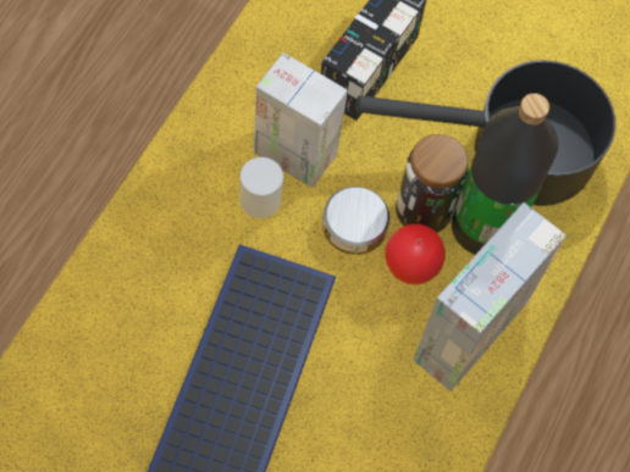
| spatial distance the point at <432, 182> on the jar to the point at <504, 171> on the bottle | 0.11m |
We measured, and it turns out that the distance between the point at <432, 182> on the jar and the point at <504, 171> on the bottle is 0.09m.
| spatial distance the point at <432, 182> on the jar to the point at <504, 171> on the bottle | 0.09m |
